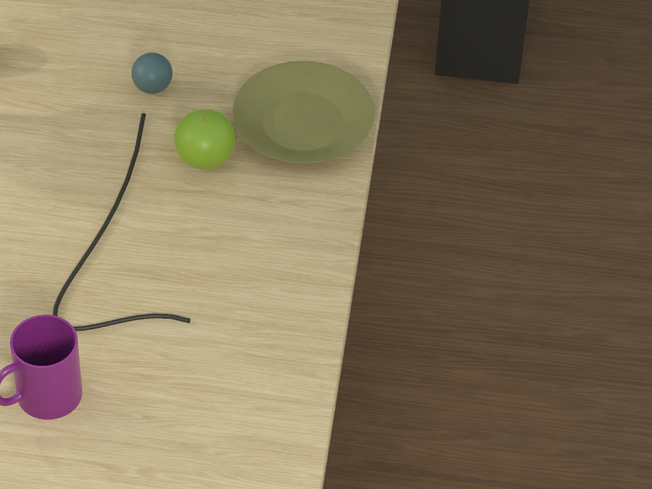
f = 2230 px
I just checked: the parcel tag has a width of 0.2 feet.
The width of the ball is 0.2 feet.
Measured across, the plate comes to 0.6 feet.
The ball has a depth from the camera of 9.9 feet.
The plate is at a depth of 10 feet.
